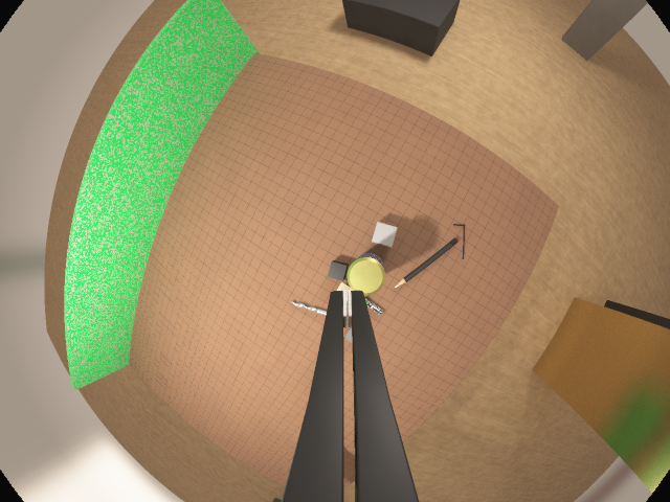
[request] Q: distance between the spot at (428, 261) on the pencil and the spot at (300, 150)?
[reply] Somewhere around 13.2 inches.
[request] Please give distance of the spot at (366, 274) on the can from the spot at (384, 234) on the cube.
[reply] ~4.5 inches
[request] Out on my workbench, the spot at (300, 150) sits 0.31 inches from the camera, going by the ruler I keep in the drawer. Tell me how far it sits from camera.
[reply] I think there's been a mix-up: it looks like 18.8 inches, not 0.31 inches.
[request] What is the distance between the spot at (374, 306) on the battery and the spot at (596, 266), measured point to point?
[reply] It's about 69.4 inches.
